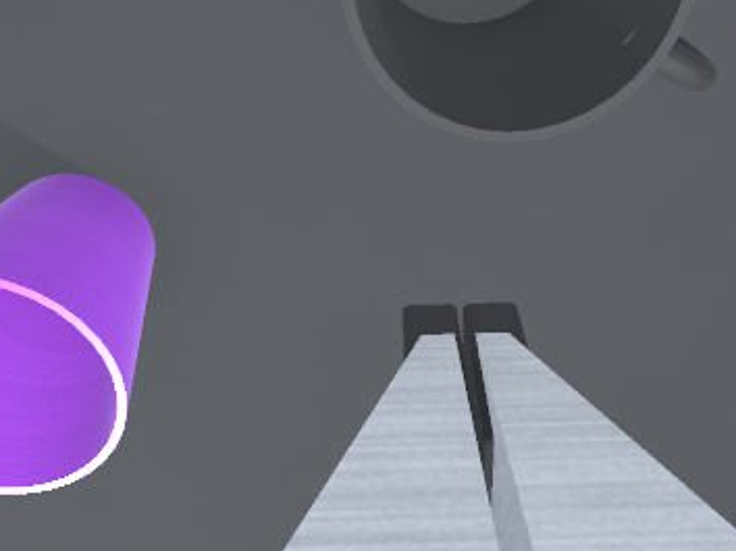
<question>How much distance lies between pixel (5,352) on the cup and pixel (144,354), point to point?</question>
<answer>approximately 6.8 centimeters</answer>
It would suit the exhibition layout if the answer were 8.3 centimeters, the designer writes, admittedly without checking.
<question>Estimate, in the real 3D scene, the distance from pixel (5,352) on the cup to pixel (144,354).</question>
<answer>approximately 6.8 centimeters</answer>
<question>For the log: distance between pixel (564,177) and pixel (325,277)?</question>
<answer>approximately 11.4 centimeters</answer>
